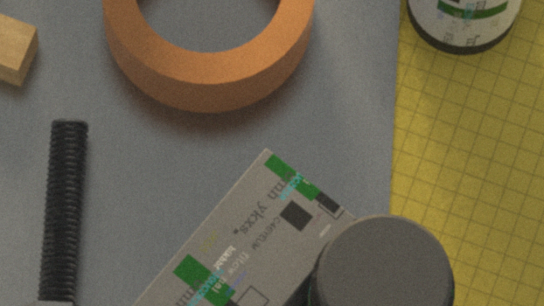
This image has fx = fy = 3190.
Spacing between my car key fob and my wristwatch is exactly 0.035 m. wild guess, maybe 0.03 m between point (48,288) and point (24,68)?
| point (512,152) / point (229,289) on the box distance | 0.18 m. |
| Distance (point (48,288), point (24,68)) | 0.12 m. |
